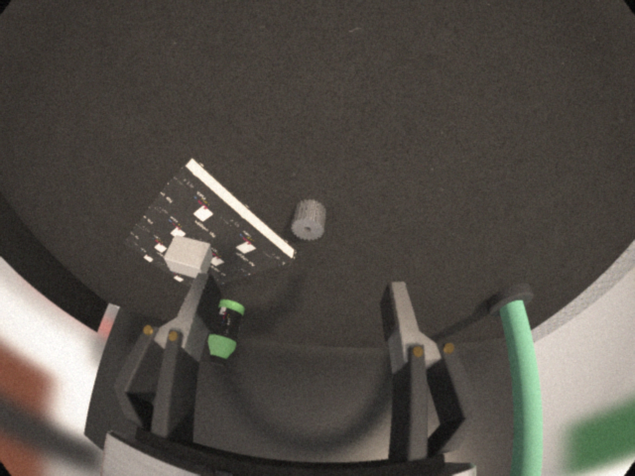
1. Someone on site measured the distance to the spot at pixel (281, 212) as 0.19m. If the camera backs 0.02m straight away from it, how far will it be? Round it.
0.21m
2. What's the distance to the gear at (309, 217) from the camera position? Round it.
0.16m
